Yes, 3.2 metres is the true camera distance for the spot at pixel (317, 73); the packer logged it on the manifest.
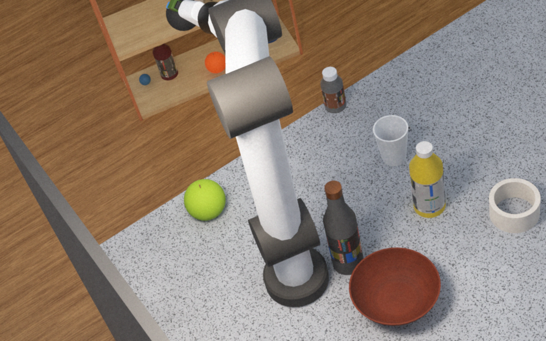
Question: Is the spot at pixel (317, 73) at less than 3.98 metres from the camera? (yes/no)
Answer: yes

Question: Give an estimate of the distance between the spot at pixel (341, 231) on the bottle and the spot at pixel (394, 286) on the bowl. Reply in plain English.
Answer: I get 0.15 metres.

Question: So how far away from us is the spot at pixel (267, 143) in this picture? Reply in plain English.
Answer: That's 1.46 metres.

